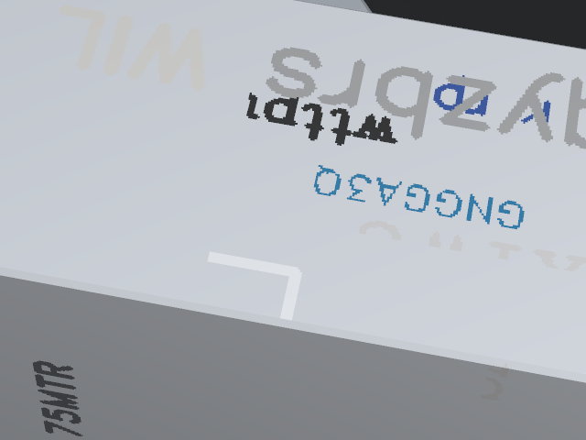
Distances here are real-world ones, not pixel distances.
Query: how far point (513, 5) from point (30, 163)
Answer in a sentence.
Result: That's roughly 0.794 m.
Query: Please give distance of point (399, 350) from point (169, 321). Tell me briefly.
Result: 0.031 m or so.
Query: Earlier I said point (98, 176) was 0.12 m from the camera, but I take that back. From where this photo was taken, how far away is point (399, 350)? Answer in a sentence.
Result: It's about 0.231 m away.
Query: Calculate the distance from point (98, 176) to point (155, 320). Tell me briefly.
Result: Approximately 0.022 m.
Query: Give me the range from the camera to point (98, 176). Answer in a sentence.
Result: Point (98, 176) sits about 0.242 m away.
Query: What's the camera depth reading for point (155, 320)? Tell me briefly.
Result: 0.236 m, roughly.
